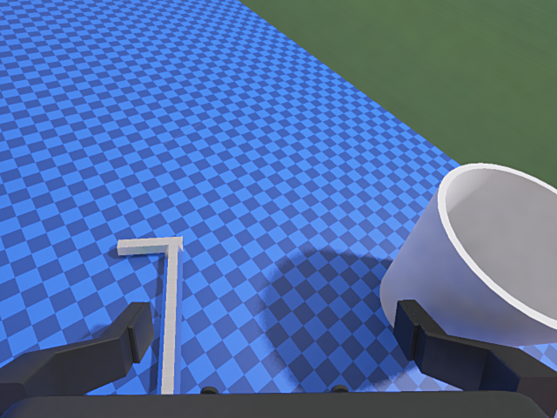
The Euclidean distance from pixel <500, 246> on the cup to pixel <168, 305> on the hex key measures 0.168 meters.
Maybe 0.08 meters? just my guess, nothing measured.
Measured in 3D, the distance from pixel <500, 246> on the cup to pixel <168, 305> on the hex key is 0.168 meters.
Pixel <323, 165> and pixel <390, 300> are 0.112 meters apart.
